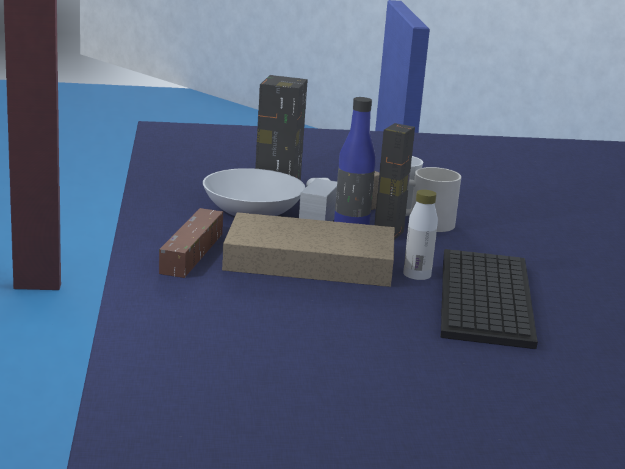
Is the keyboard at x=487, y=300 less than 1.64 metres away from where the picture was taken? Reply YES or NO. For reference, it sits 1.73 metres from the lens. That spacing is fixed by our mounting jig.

NO.

